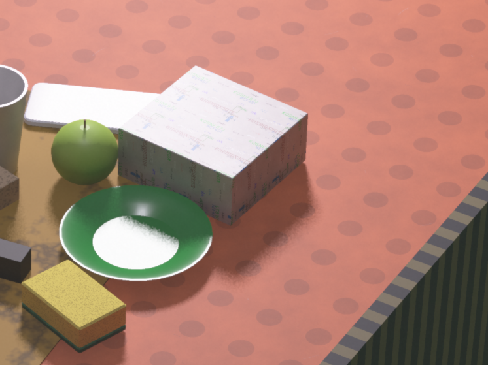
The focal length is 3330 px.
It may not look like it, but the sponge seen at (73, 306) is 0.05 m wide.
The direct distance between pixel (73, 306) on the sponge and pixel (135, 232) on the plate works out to 0.12 m.
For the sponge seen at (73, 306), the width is 0.05 m.
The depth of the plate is 2.51 m.
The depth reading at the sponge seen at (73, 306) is 2.41 m.
